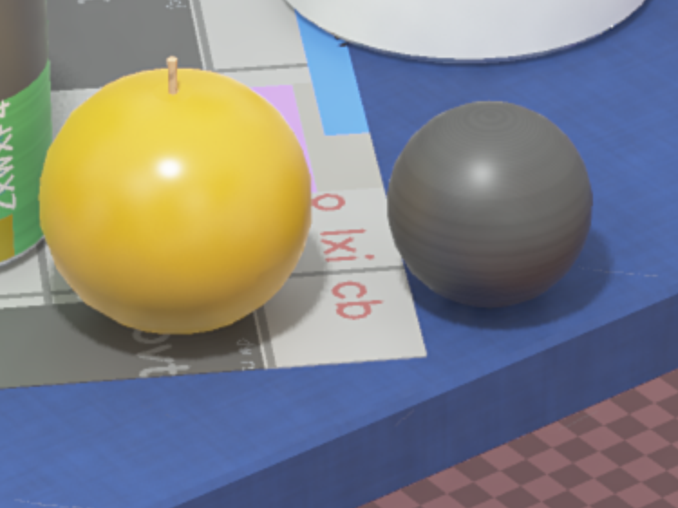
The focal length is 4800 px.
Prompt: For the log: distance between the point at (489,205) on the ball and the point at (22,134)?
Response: 13 cm

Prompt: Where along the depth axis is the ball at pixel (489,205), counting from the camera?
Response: 129 cm

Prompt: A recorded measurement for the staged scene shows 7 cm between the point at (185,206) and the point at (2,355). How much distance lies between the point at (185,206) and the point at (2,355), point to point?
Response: 7 cm

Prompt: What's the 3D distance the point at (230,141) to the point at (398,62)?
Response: 16 cm

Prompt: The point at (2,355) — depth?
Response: 124 cm

